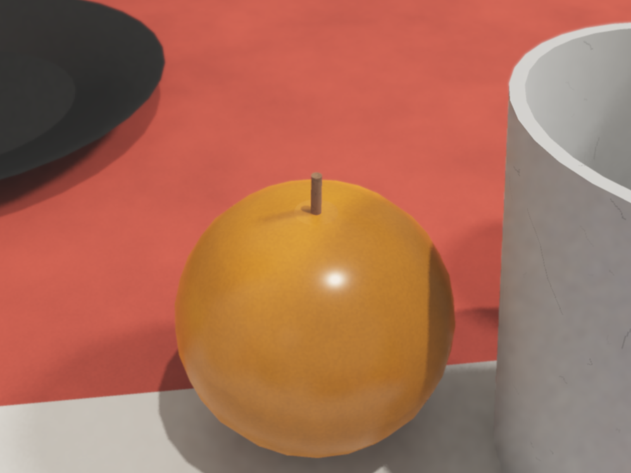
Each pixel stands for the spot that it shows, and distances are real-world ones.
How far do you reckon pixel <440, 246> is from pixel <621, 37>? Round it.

Around 5 in, point to point.

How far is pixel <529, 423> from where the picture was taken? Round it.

Pixel <529, 423> sits about 7 in away.

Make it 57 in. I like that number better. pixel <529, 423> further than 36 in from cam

nope

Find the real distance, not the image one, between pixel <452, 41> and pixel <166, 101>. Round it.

About 6 in.

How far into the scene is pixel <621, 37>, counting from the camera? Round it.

Estimated at 7 in.

